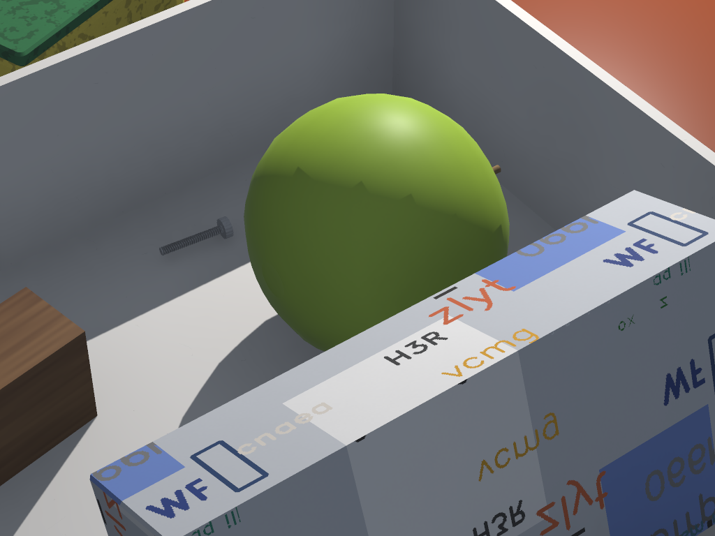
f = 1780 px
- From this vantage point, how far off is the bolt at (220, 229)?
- around 23.4 inches
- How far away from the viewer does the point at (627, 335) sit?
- around 17.9 inches
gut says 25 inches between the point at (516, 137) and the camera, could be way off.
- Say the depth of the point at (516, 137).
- around 23.5 inches
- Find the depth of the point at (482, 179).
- around 20.4 inches
